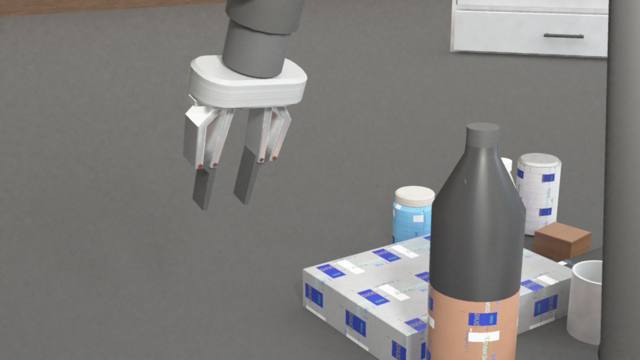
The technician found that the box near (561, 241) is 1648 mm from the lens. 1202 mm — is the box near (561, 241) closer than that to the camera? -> No
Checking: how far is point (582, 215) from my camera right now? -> 1899 mm
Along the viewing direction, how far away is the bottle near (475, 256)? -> 1020 mm
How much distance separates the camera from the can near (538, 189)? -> 1740 mm
